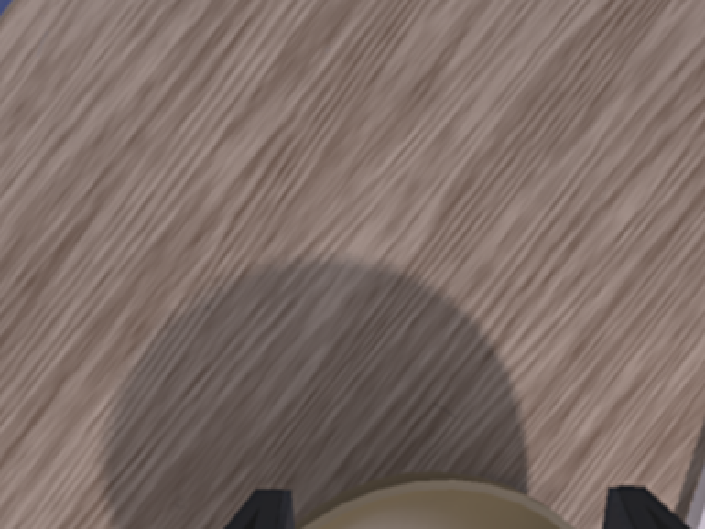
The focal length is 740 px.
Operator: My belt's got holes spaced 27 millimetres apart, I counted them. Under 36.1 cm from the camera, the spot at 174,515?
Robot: Yes.
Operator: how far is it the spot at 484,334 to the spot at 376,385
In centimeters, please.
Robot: 4.5 cm.
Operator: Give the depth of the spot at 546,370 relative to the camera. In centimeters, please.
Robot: 28.2 cm.
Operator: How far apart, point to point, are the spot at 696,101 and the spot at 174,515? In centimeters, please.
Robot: 24.6 cm.
